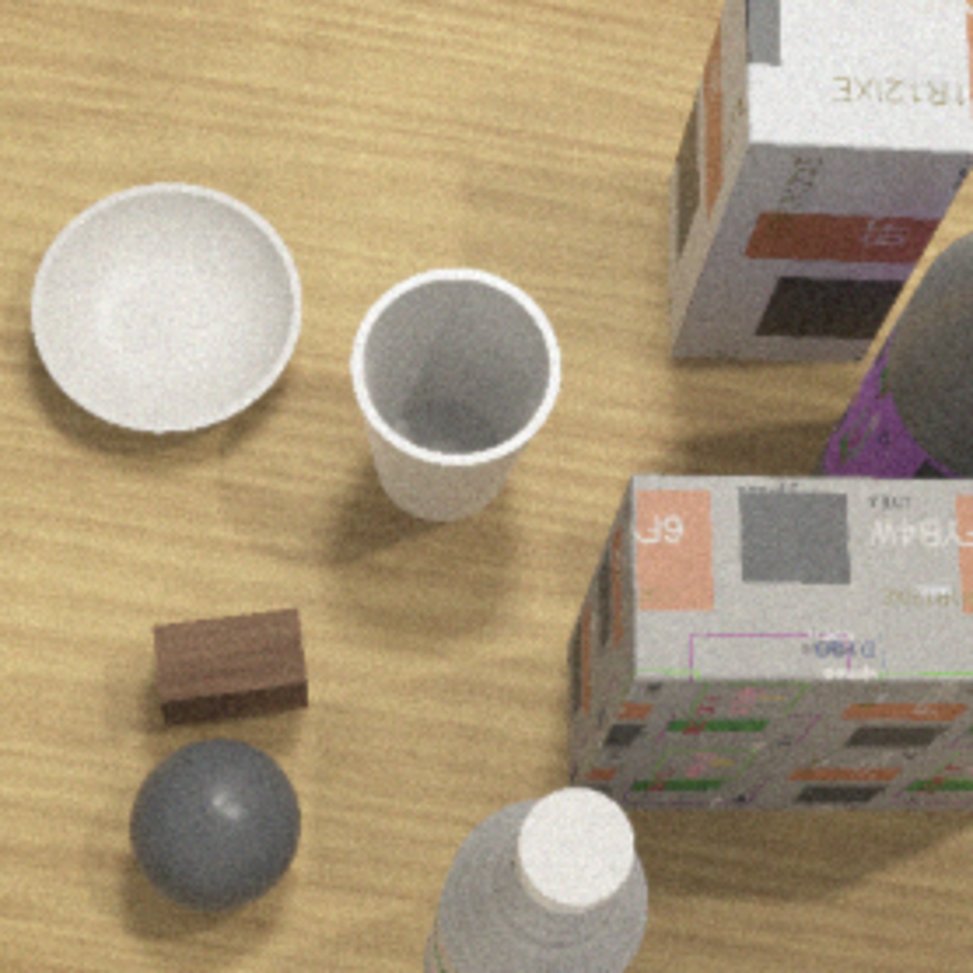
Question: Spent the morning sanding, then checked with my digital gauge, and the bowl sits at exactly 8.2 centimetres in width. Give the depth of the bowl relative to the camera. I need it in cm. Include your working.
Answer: Actual size: about 8.2 cm (given)
Endpoints: (33, 308), (299, 308)
Size in the image = 299 - 33 = 266 px
Focal length: about 2640 px
Depth = focal length * actual size / size in the image = 2640 * 8.2 / 266 = 81.4 cm
